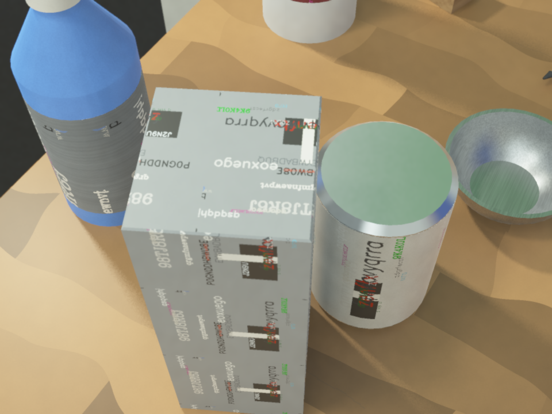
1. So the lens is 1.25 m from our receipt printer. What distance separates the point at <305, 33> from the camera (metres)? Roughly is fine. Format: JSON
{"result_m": 0.58}
